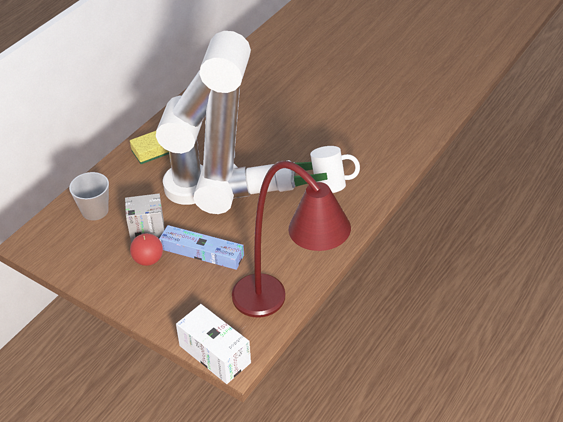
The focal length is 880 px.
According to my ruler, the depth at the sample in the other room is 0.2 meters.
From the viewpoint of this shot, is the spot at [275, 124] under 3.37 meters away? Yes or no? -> yes
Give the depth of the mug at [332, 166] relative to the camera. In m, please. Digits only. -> 1.9
